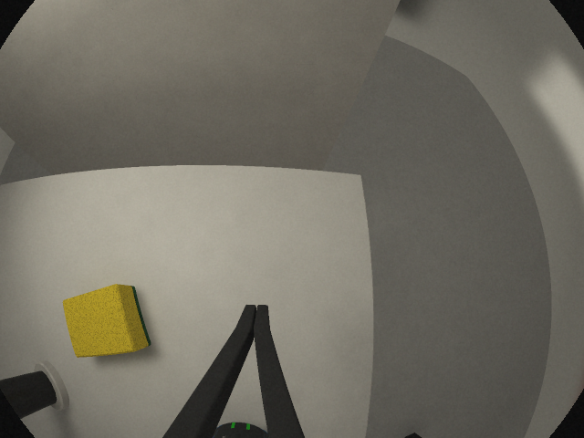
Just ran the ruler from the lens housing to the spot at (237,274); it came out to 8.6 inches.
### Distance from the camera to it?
8.6 inches.

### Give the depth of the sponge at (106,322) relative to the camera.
5.6 inches.

